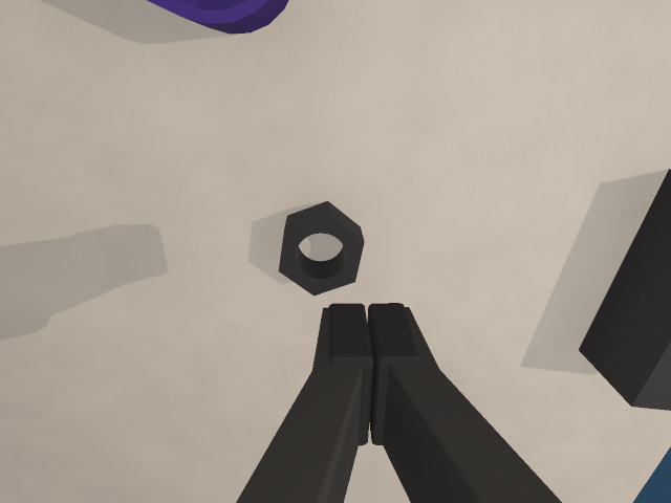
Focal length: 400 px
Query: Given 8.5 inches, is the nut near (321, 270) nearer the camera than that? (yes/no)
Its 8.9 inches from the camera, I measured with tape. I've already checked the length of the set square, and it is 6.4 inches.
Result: no
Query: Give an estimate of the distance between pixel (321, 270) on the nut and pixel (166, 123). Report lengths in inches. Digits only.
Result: 4.4
